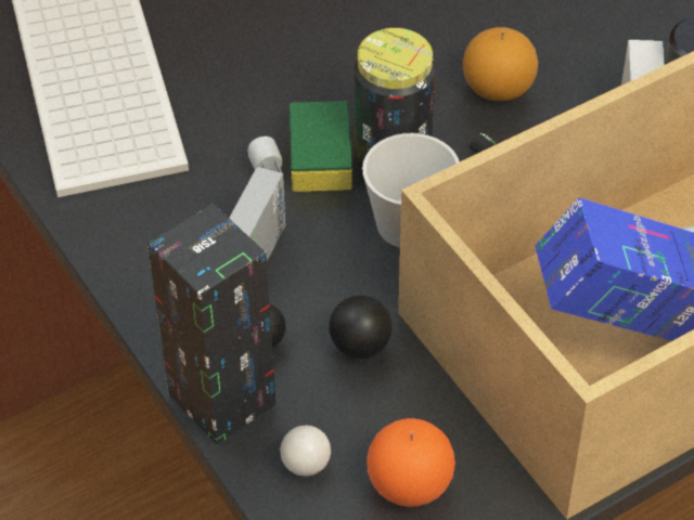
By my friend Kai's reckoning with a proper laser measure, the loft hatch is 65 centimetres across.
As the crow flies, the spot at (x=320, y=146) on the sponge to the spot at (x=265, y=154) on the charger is 5 centimetres.
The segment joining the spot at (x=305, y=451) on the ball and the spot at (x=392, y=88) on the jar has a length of 36 centimetres.
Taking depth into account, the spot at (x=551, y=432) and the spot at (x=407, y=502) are 13 centimetres apart.
